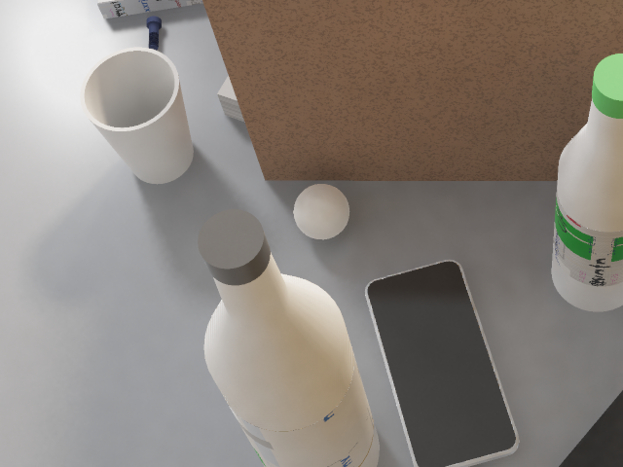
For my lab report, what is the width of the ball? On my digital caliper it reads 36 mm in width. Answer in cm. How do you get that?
Actual span = 3.6 cm (your figure)
Answer: 3.6 cm
